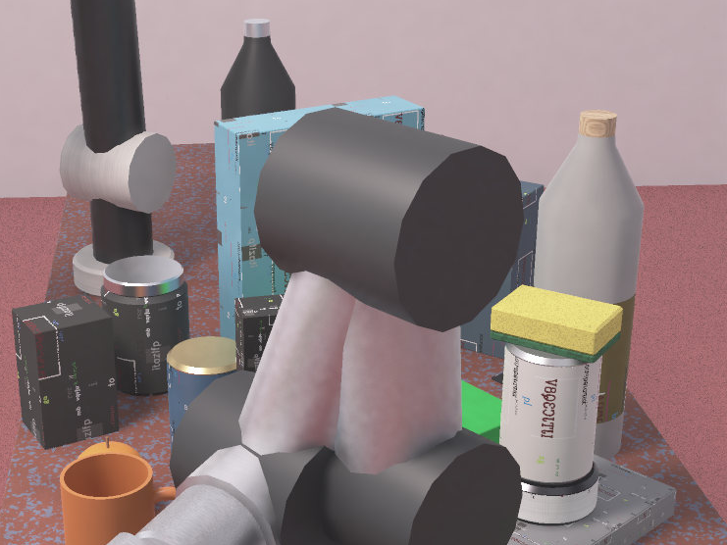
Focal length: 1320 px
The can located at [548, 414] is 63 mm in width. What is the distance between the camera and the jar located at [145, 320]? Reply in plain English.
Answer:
1129 mm.
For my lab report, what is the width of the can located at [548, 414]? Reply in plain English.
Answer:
63 mm
